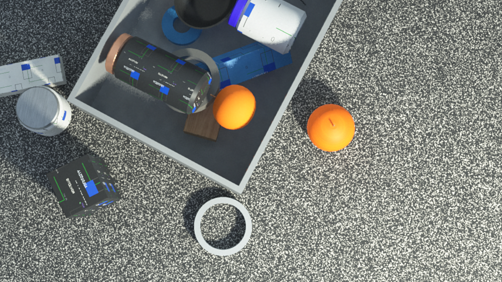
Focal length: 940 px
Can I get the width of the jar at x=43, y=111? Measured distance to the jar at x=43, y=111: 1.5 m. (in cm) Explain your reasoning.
Distance from the camera = 150.0 cm (as stated)
Opposite edges: (33, 131), (53, 90)
Span in pixels = √((53 - 33)² + (131 - 90)²) = 46 px
Real span = distance from the camera × span in pixels / focal length = 150.0 × 46 / 940 = 7.3 cm
